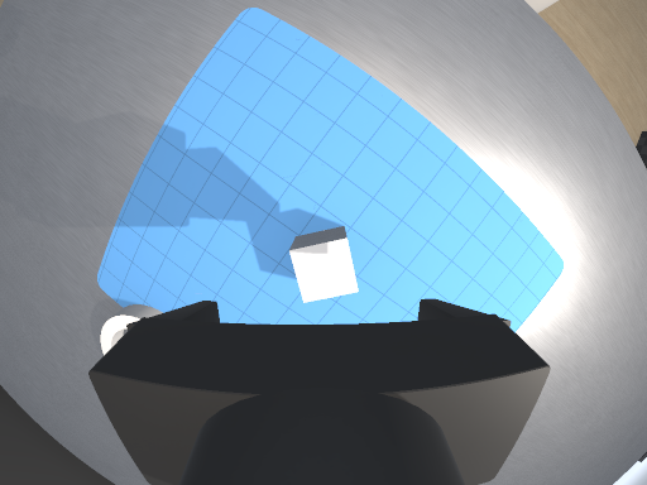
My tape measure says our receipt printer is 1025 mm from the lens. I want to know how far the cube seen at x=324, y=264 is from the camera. approx. 201 mm
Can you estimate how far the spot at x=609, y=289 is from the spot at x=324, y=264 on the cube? approx. 341 mm
